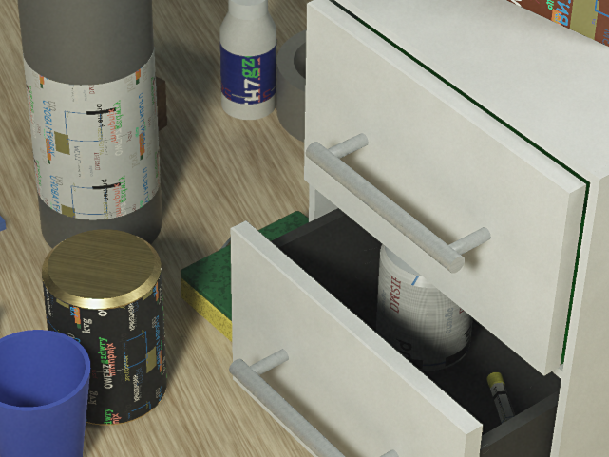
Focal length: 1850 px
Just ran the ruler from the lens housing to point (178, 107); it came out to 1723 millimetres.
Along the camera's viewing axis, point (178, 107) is 1723 millimetres out.
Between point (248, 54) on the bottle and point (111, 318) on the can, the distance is 406 millimetres.
